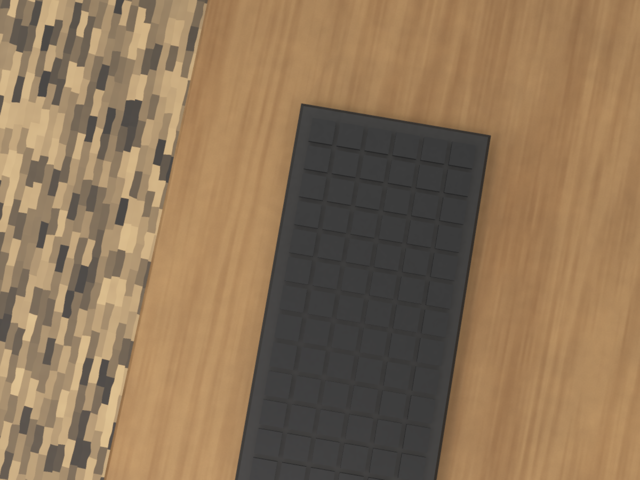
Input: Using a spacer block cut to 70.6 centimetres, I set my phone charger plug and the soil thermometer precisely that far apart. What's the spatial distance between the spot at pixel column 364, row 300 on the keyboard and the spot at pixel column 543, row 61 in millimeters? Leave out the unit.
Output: 208
